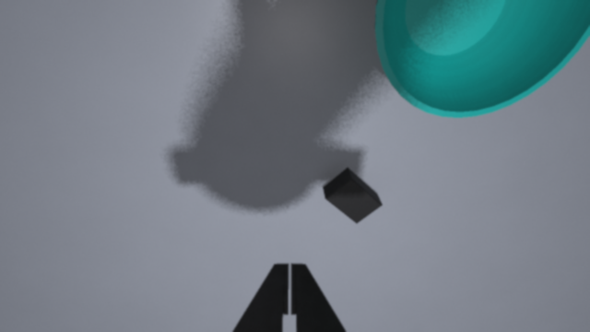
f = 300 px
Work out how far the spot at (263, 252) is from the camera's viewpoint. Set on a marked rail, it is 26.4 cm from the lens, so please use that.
26.4 cm
